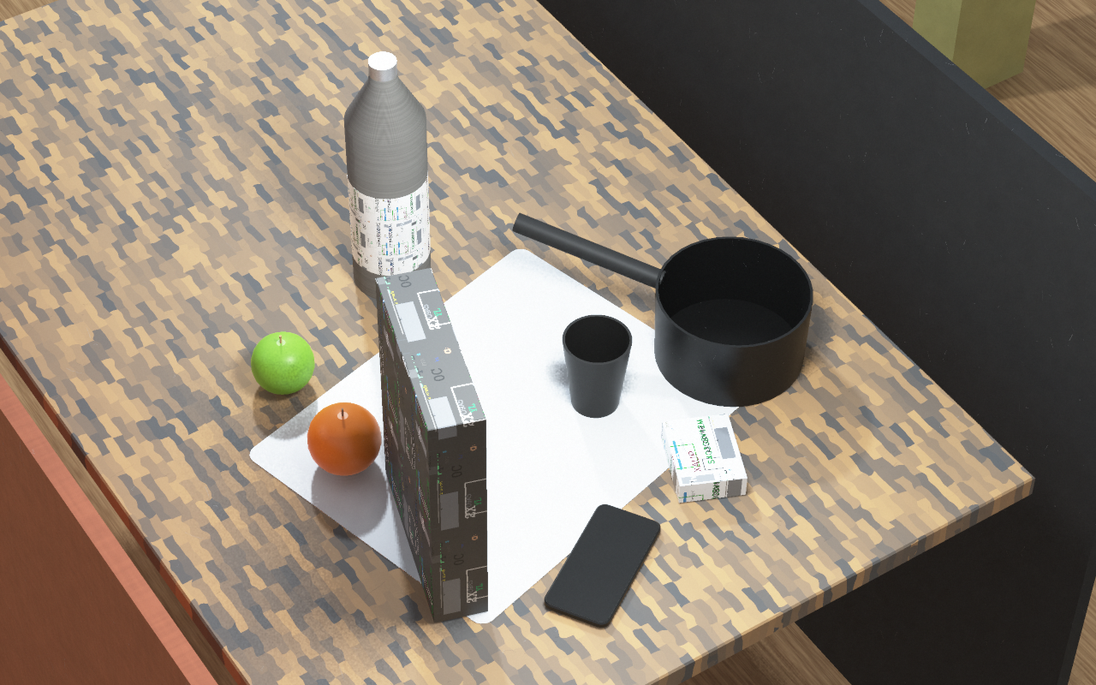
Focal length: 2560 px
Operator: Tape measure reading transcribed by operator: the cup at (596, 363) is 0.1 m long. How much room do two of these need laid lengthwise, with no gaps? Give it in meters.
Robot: 0.2 m.
